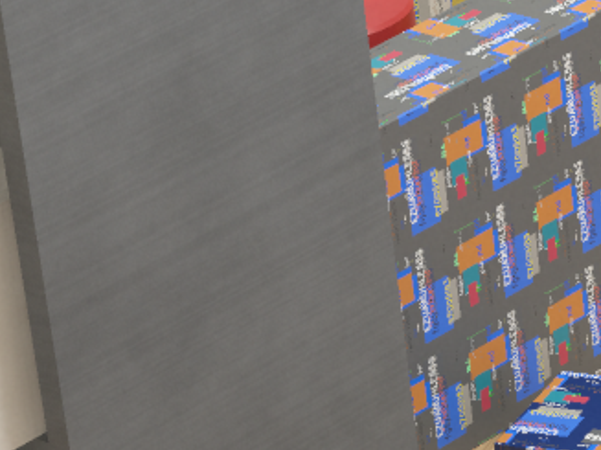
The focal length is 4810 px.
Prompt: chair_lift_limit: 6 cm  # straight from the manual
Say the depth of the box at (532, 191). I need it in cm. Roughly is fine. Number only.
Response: 213

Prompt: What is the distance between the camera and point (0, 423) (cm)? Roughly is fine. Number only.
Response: 185

